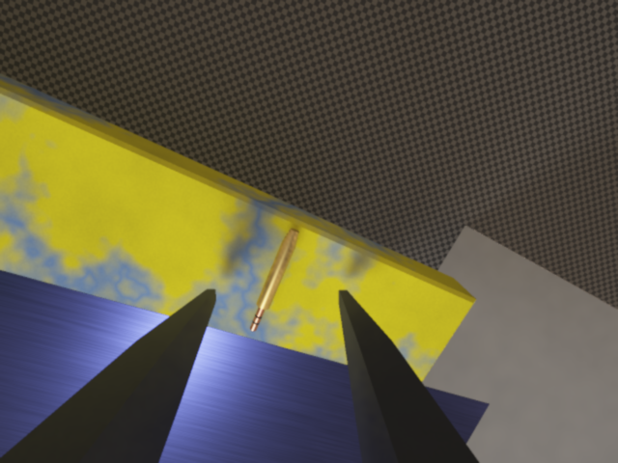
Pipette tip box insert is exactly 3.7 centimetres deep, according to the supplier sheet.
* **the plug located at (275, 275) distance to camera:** 15.2 centimetres
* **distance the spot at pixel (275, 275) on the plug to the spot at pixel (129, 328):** 7.8 centimetres
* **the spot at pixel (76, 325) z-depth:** 16.4 centimetres
